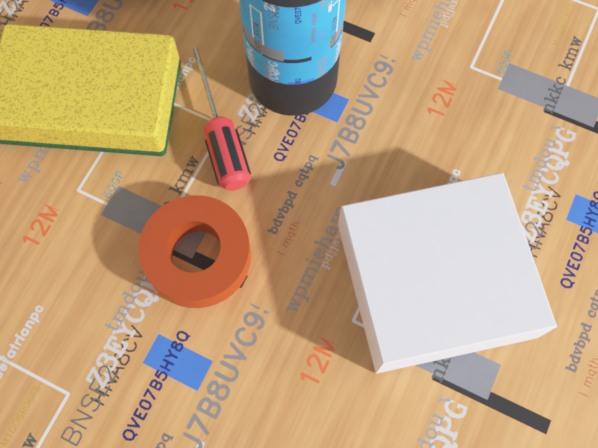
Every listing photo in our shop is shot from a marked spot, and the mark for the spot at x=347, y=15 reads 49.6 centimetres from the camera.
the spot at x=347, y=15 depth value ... 49.6 centimetres
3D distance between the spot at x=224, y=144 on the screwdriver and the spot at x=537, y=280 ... 20 centimetres
